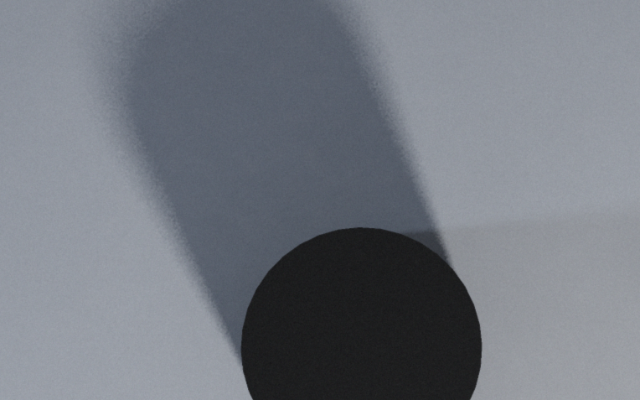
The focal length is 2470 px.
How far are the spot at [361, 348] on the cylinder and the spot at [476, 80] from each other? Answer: 6.7 centimeters
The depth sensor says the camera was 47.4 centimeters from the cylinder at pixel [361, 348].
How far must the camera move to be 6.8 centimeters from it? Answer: 40.6 centimeters
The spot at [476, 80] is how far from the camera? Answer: 50.7 centimeters
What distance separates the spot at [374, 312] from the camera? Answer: 47.5 centimeters
